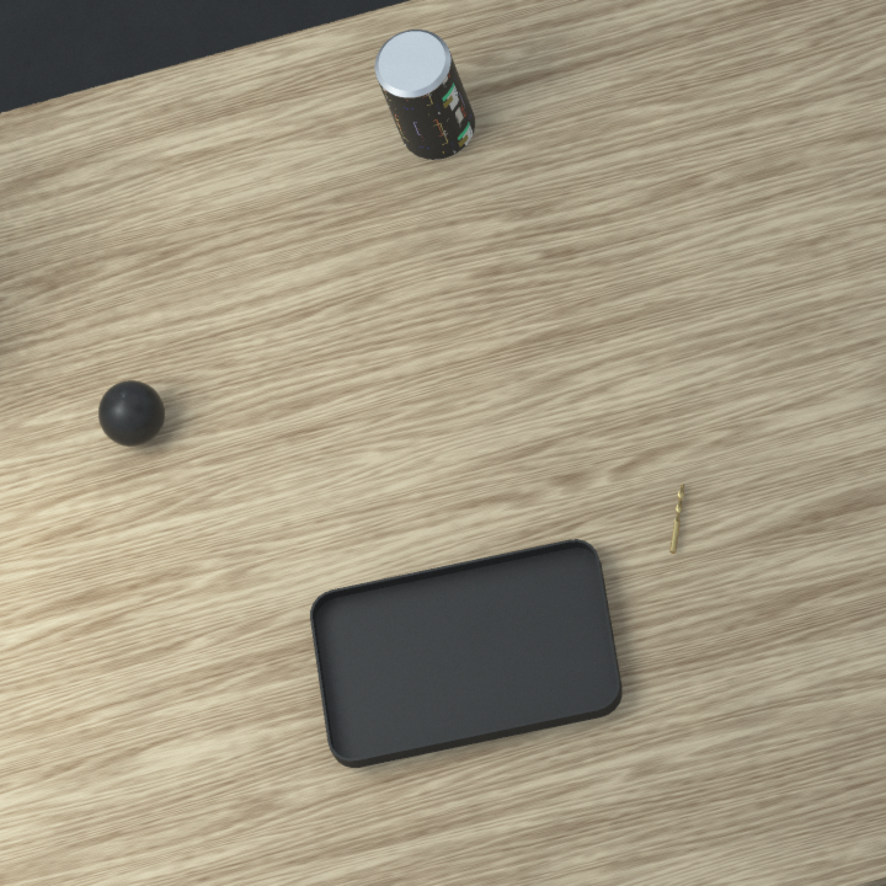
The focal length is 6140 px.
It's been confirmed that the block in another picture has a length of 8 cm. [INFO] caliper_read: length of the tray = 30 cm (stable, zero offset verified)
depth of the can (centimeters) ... 631
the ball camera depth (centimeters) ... 629
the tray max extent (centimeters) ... 30
